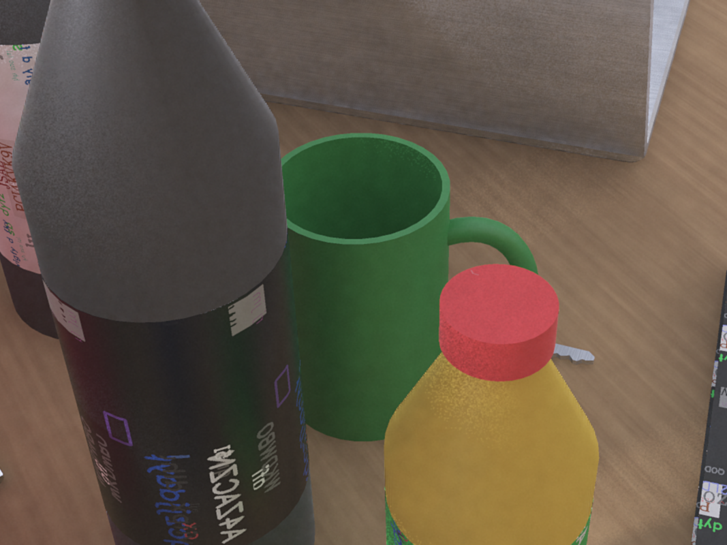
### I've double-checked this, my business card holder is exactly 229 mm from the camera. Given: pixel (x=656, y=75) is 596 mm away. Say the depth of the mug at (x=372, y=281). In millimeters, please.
roughly 384 mm

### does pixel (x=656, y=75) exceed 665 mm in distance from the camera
no

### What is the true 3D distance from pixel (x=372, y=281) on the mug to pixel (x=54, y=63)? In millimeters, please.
roughly 144 mm

